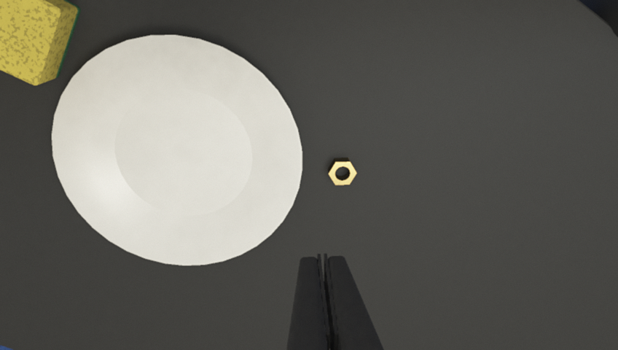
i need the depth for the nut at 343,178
0.46 m
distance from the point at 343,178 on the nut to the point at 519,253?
0.243 m
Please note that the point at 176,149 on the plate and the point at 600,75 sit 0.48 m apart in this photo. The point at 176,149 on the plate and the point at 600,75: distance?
0.48 m
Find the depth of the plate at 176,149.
0.482 m
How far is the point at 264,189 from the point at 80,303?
0.297 m
